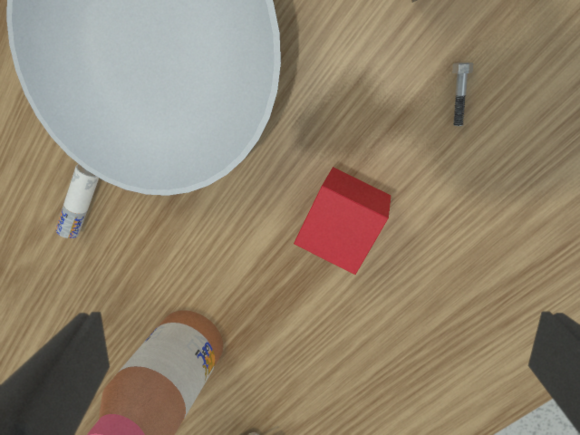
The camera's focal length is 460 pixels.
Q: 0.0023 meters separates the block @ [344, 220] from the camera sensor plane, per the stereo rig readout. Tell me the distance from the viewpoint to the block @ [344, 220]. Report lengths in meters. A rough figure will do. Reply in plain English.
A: 0.0023 meters can't be right. It looks like about 0.22 meters.
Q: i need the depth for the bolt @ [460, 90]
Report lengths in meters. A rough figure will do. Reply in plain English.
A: Close to 0.21 meters.
